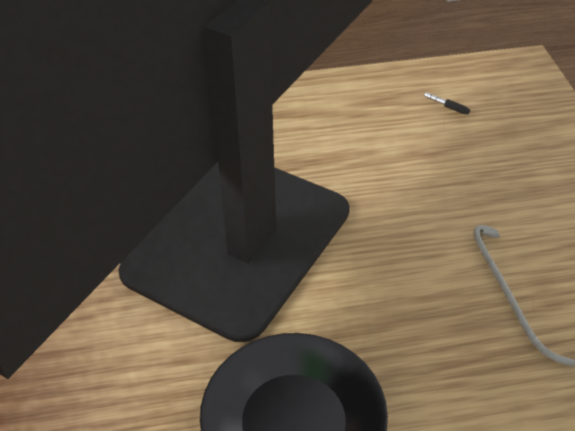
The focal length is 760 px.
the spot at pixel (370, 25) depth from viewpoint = 249.3 centimeters
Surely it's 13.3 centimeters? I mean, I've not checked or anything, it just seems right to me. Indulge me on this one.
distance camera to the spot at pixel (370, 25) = 249.3 centimeters
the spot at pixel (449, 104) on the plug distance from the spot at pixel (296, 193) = 24.8 centimeters
